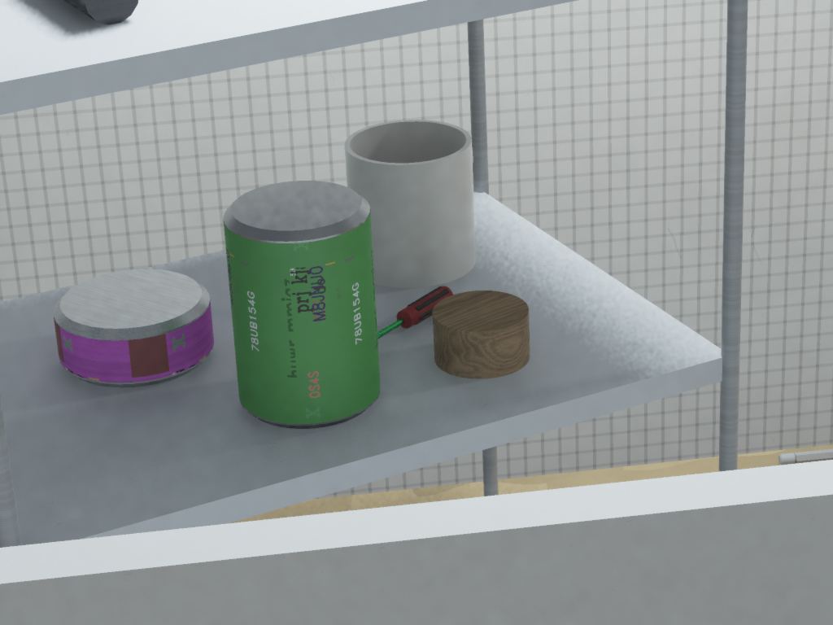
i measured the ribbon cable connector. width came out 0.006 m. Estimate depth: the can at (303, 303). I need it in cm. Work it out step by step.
True size ≈ 7.3 cm
Opposite edges: (231, 309), (375, 300)
Size in the image = sqrt((375 - 231)^2 + (309 - 300)^2) = 144 px
Focal length ≈ 2150 px
Distance from the camera = focal length * true size / size in the image = 2150 * 7.3 / 144 = 109.0 cm
